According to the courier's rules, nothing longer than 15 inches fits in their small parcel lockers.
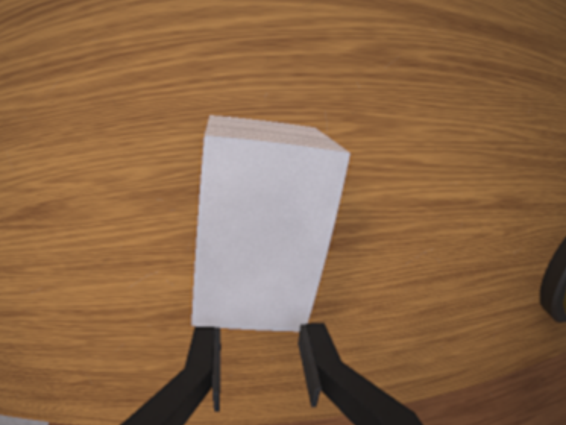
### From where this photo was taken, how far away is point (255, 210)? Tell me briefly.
Close to 4.7 inches.

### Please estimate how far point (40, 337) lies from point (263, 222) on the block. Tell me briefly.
Around 7 inches, point to point.

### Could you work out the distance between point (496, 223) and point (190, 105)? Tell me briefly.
About 7.5 inches, straight-line.

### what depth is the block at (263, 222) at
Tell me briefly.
I'd estimate 4.8 inches.

